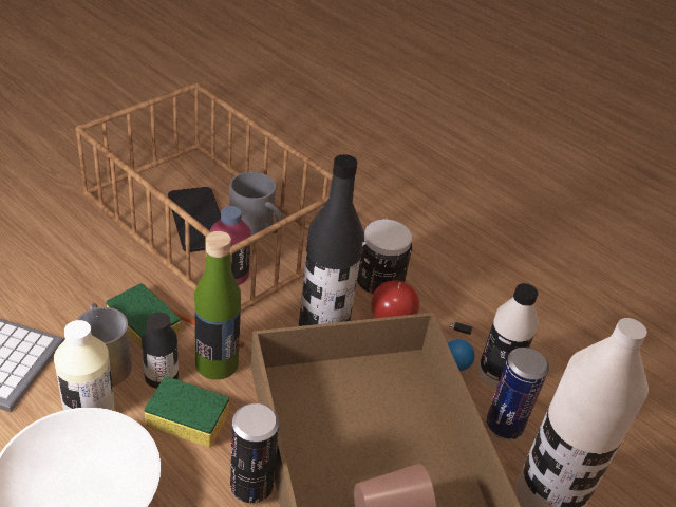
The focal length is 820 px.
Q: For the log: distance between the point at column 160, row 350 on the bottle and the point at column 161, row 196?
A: Around 25.3 centimetres, point to point.
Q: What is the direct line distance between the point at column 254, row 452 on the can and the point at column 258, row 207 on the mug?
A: Roughly 50.4 centimetres.
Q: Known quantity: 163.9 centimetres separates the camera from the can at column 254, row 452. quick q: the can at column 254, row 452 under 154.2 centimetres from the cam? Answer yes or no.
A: no
